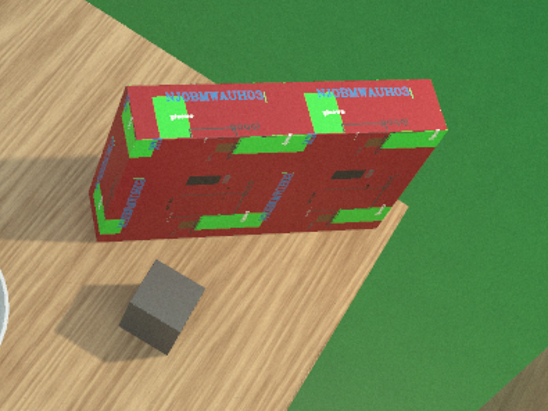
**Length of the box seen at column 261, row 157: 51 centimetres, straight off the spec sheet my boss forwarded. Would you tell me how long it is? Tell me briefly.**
The overall length of the box seen at column 261, row 157 works out to 51 centimetres.

